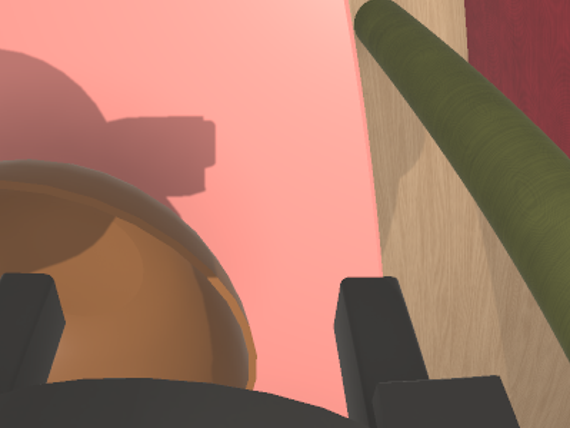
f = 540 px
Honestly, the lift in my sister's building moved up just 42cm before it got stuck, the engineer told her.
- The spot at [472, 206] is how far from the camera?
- 110cm.
